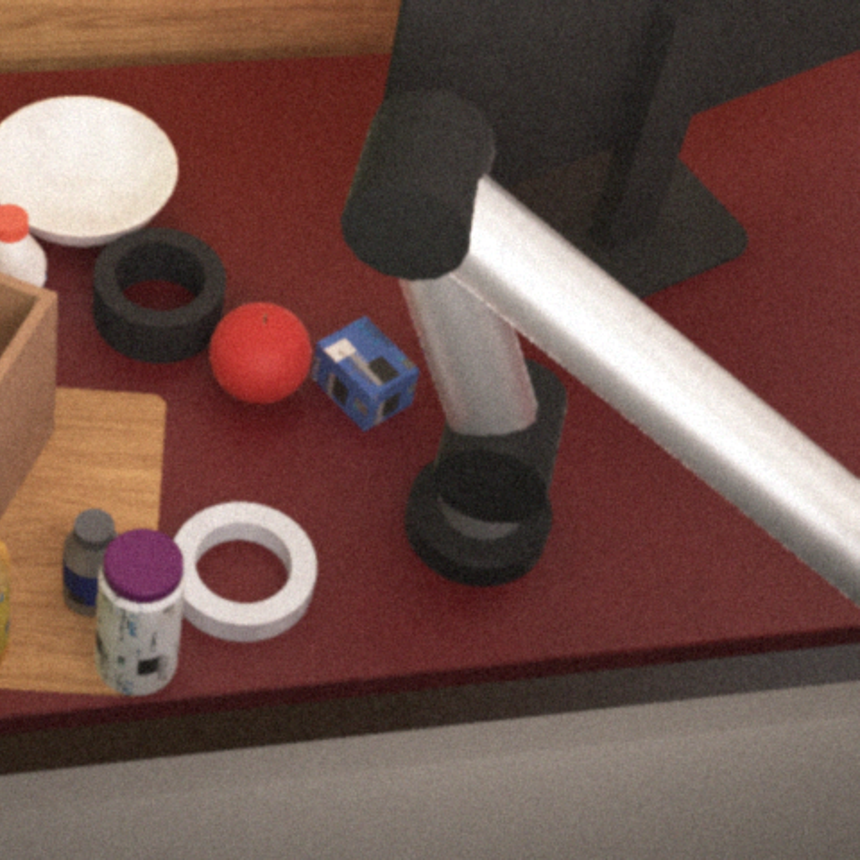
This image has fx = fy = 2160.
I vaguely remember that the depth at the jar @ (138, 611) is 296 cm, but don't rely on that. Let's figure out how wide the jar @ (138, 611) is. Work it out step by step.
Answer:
Depth ~ 154.2 cm
Edge pixels: (97, 609), (181, 614)
Size in the image = sqrt((181 - 97)**2 + (614 - 609)**2) = 84 px
Actual size = depth * size in the image / focal length = 154.2 * 84 / 2160 = 6.0 cm
